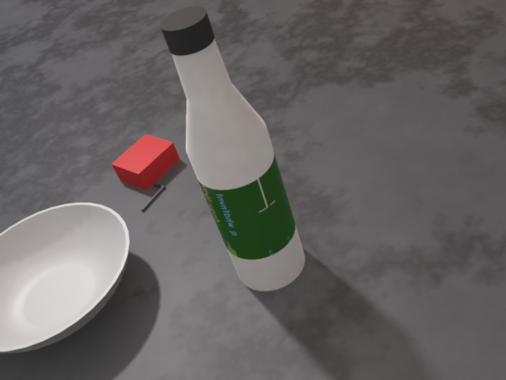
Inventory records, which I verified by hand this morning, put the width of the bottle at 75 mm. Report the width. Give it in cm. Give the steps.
Actual size: about 7.5 cm (your figure)
No estimate is needed, so the answer is 7.5 cm.
